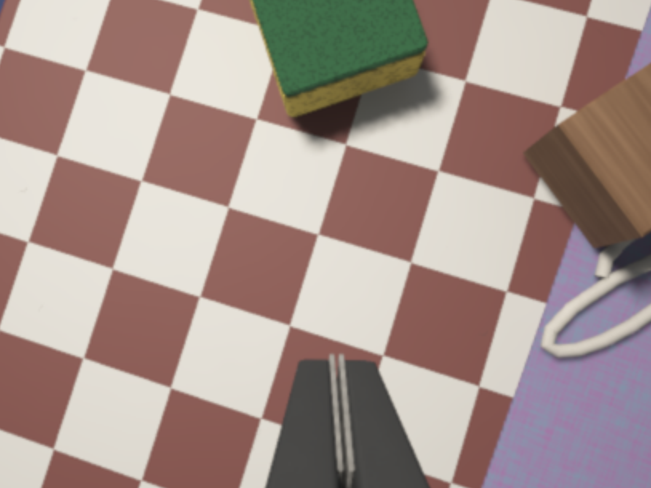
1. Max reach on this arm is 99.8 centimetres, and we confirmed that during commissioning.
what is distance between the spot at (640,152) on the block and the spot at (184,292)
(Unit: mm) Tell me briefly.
approx 208 mm
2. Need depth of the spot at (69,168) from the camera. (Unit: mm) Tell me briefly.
Estimated at 353 mm.
